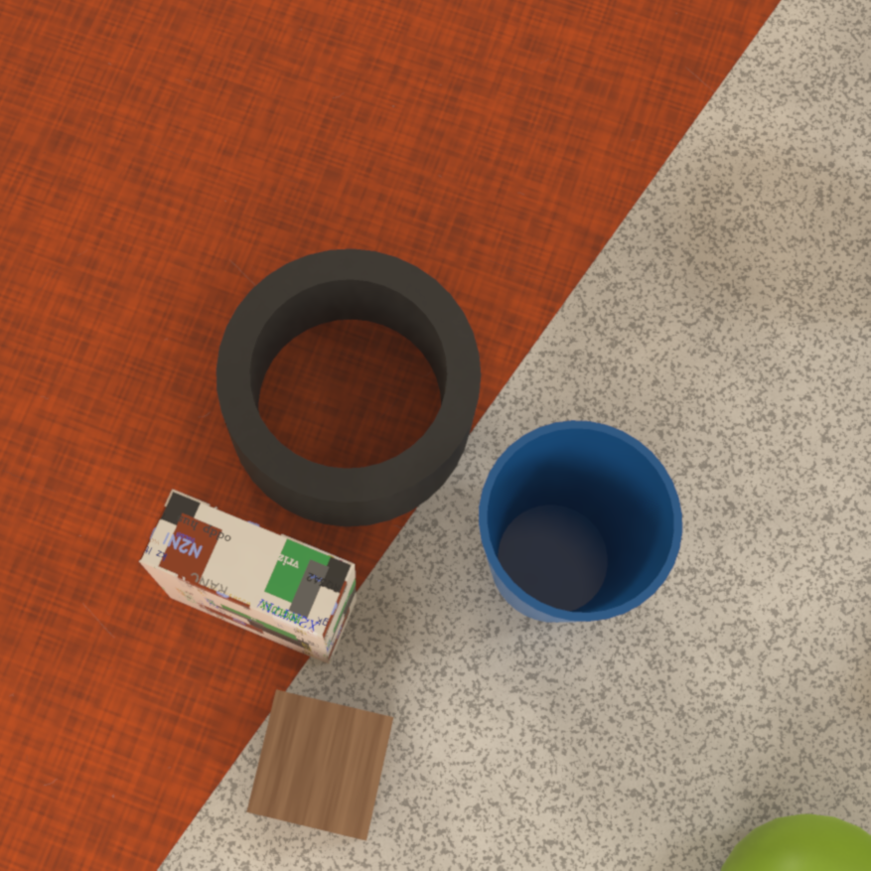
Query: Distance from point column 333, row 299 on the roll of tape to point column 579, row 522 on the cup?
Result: 13.4 cm.
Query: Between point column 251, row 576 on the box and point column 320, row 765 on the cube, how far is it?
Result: 7.8 cm.
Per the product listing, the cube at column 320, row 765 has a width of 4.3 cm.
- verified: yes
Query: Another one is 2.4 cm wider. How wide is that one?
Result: 6.7 cm.
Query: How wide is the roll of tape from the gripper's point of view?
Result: 10 cm.
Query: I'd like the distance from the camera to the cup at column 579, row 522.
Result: 58.9 cm.
